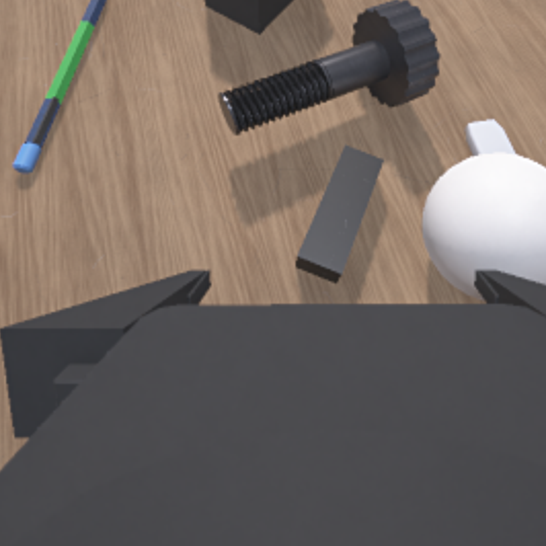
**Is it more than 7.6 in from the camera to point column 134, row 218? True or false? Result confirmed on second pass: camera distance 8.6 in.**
true

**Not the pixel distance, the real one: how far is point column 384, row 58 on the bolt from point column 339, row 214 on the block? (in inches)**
around 3.5 in

